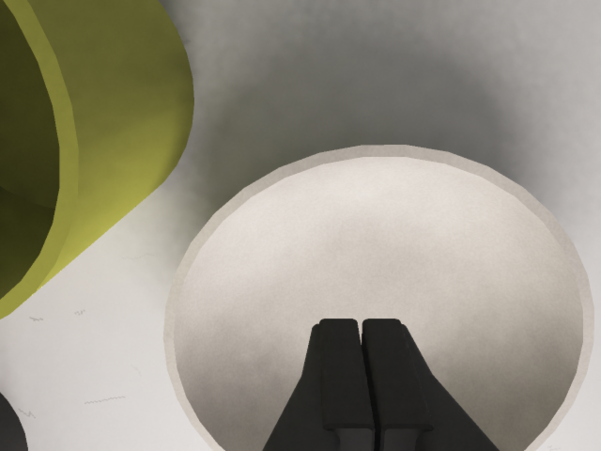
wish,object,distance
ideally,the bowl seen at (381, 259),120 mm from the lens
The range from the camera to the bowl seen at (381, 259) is 159 mm.
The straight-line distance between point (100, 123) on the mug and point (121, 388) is 133 mm.
